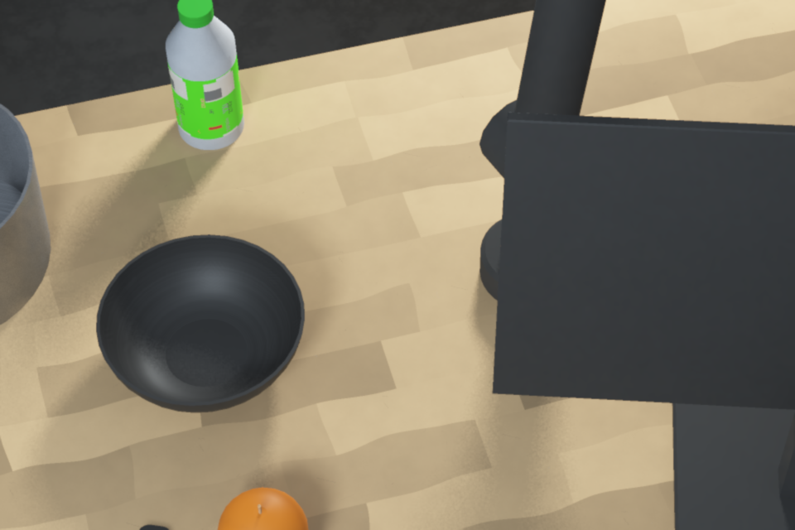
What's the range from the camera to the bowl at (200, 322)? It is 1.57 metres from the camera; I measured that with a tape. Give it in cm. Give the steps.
Depth ≈ 157.0 cm (as stated)
No estimate is needed, so the answer is 157.0 cm.
